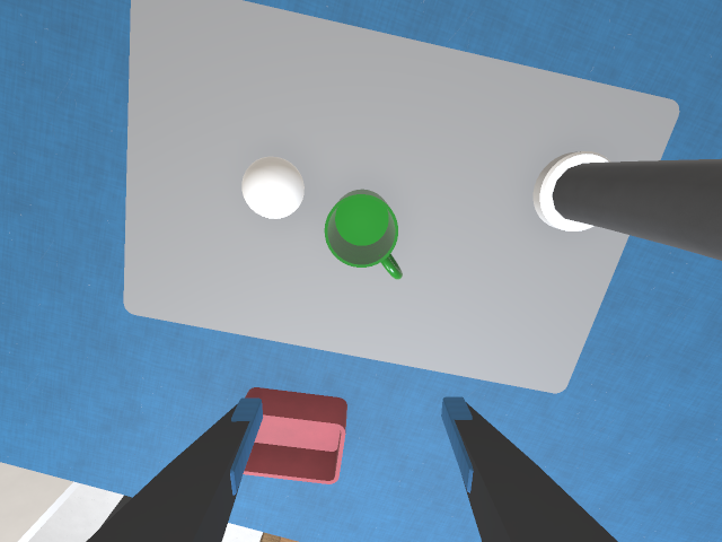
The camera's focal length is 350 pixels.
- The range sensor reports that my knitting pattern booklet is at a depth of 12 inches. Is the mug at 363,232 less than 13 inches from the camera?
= No
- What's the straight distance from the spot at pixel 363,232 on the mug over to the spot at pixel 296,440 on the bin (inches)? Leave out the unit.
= 13
